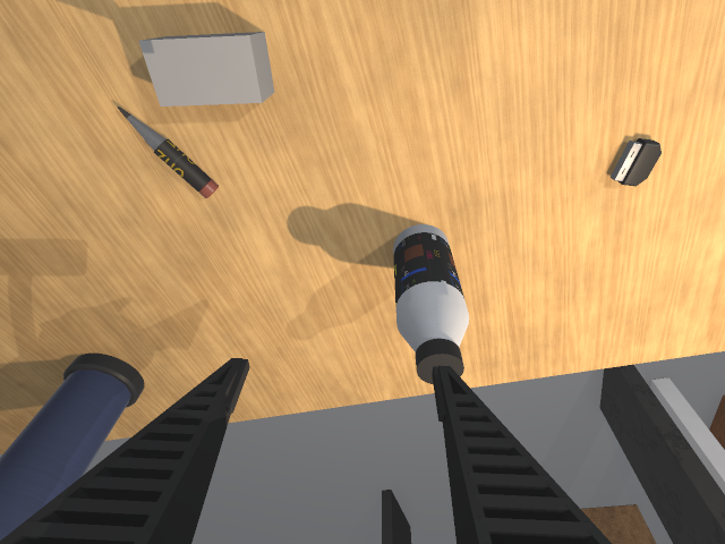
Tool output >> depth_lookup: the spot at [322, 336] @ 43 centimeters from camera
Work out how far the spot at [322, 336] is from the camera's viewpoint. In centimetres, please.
43 centimetres.
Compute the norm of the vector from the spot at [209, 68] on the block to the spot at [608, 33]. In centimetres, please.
26.6 centimetres.
